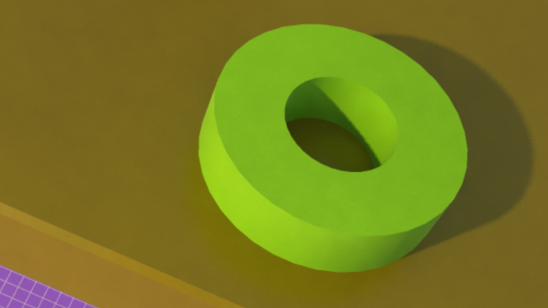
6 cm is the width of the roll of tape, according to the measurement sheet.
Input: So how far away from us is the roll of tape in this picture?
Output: 24 cm
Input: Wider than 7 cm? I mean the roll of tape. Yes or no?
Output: no
